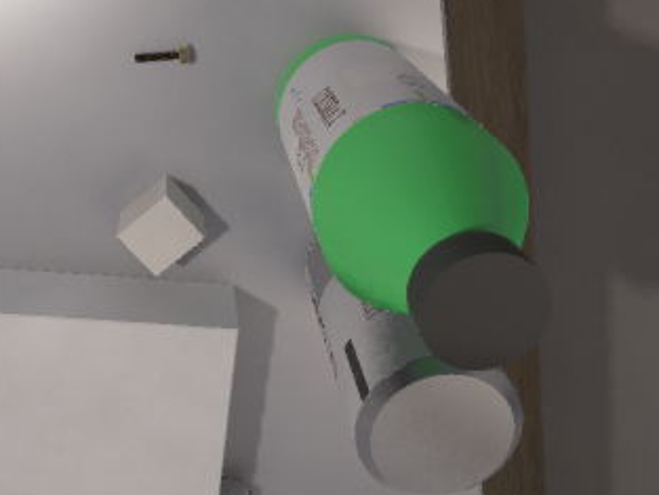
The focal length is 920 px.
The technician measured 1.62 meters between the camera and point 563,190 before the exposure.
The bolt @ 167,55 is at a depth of 0.449 meters.
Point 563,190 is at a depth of 1.62 meters.
